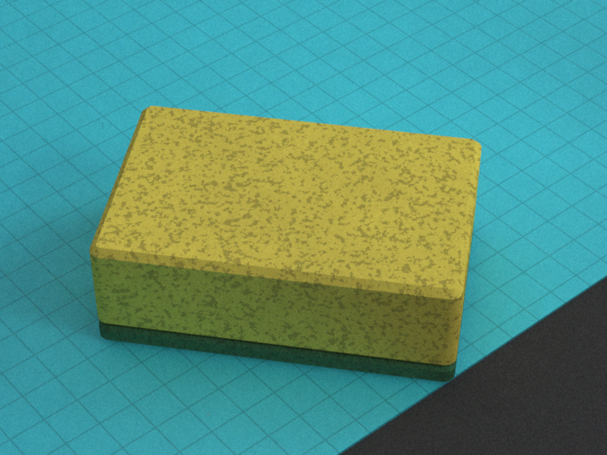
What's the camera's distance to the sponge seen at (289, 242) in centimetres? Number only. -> 43.1
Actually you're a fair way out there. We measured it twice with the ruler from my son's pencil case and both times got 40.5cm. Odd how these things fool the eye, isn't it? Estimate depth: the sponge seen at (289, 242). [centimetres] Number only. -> 40.5
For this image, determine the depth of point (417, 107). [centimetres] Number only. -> 50
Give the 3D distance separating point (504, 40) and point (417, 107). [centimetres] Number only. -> 4.8
